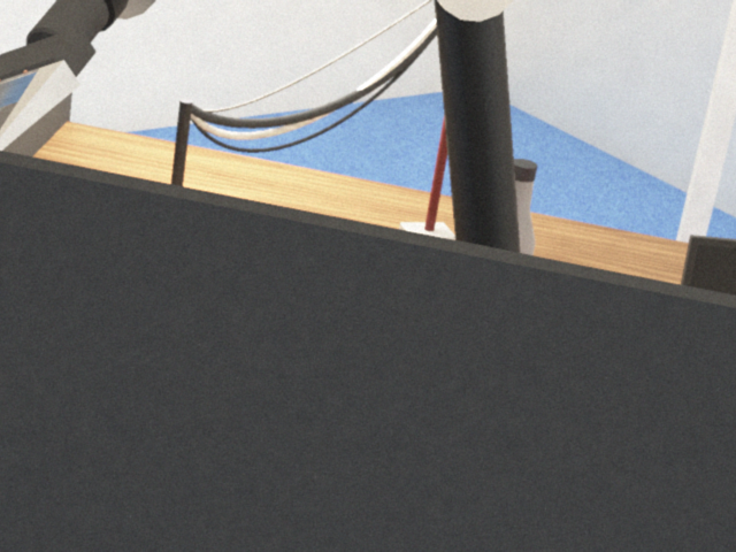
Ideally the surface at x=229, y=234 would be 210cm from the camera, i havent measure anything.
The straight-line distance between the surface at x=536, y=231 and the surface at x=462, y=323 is 132cm.
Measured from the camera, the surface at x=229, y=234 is 115cm away.
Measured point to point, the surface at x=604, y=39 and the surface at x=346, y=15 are 68cm apart.
